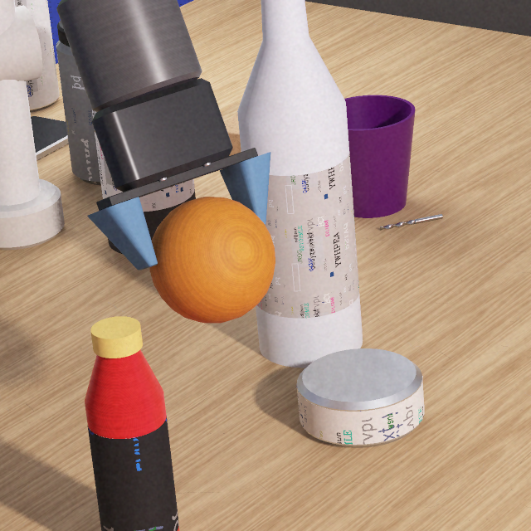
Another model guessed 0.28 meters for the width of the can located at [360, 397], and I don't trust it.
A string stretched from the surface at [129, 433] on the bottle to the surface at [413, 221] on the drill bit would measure 0.54 meters.
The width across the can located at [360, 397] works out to 0.08 meters.
